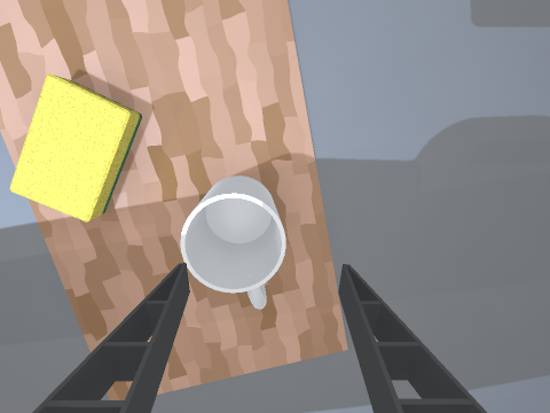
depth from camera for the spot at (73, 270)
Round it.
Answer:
around 30 cm
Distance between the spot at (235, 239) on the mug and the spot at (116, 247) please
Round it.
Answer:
around 12 cm
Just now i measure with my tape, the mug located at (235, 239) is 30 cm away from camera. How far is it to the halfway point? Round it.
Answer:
15 cm
